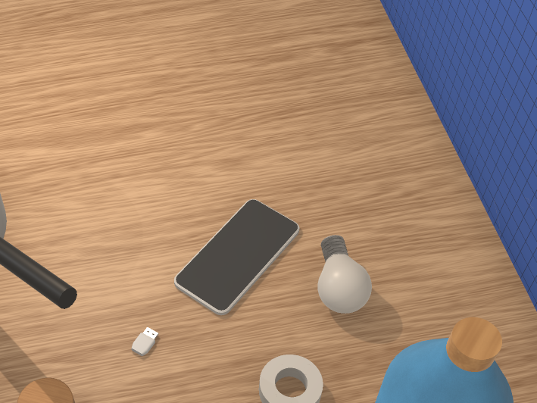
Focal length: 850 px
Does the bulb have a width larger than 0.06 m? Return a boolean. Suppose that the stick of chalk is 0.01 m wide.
false

